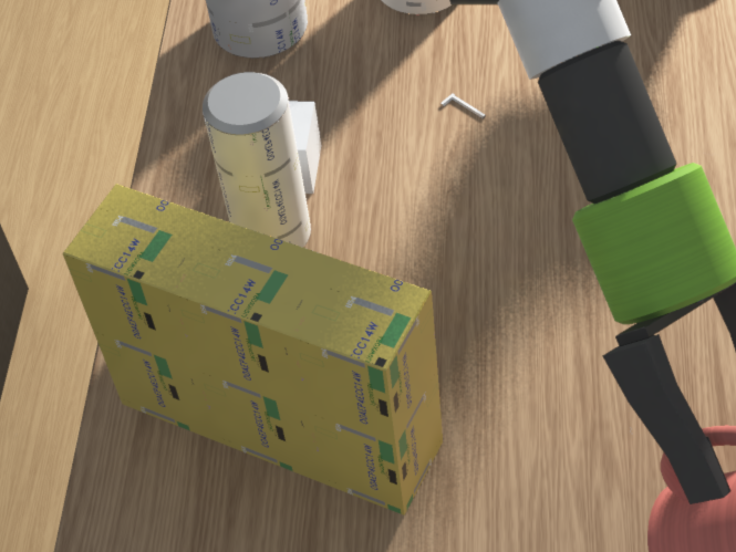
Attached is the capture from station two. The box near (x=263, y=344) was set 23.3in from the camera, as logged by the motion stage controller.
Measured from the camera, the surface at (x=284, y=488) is 26.4in away.
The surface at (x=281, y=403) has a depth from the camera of 24.6in.
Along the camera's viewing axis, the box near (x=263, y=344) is 23.3in out.
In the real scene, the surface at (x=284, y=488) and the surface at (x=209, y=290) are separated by 4.9in, point to point.
